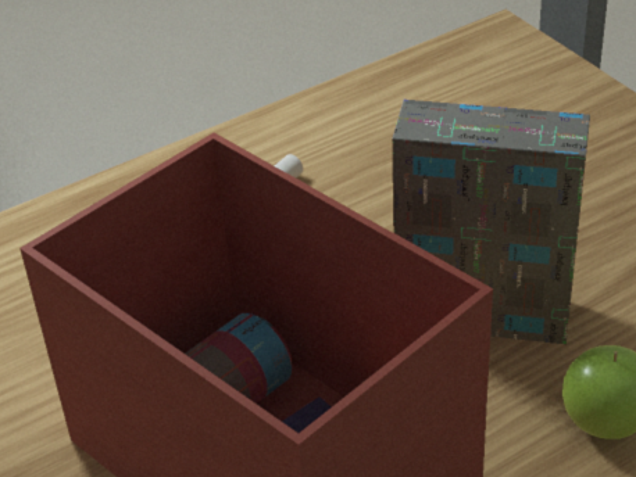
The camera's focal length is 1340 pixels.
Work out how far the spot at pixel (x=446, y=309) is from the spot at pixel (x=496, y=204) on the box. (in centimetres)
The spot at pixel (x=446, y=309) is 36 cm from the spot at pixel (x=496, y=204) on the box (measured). 36 cm
